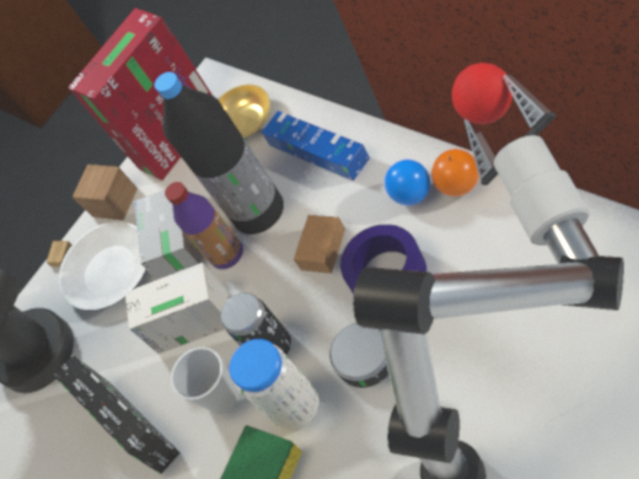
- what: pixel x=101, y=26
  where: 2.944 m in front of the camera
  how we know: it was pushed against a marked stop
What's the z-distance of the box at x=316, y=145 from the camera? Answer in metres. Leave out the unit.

1.405

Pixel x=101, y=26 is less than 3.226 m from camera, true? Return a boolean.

True

